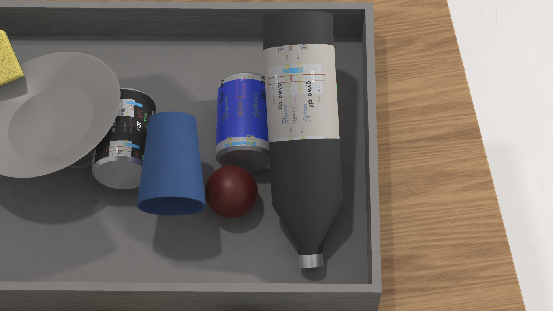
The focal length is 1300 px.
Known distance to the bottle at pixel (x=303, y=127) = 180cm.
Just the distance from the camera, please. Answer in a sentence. The bottle at pixel (x=303, y=127) is at a depth of 180cm.
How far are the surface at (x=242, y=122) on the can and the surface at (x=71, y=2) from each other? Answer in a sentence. As the crow flies, the surface at (x=242, y=122) on the can to the surface at (x=71, y=2) is 33cm.
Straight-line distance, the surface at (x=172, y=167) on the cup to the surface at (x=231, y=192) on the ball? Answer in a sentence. A string stretched from the surface at (x=172, y=167) on the cup to the surface at (x=231, y=192) on the ball would measure 11cm.
